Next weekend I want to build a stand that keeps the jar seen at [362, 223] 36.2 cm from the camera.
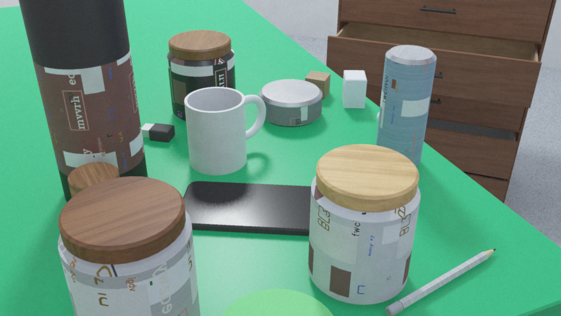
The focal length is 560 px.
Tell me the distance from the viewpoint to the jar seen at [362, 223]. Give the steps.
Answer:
Actual size: about 8.3 cm
Edge pixels: (310, 221), (415, 226)
Apparent size = sqrt((415 - 310)^2 + (226 - 221)^2) = 105 px
Depth = focal length * actual size / apparent size = 560 * 8.3 / 105 = 44.3 cm
